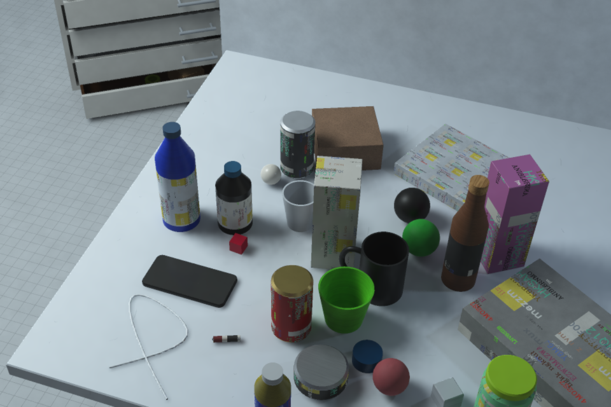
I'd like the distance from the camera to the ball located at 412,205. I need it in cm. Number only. 155.9
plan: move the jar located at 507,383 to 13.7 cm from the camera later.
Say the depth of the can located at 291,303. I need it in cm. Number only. 132.9
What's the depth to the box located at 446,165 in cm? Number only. 168.1
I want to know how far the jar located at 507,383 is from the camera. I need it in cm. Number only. 119.8
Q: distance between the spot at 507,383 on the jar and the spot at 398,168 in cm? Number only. 58.9
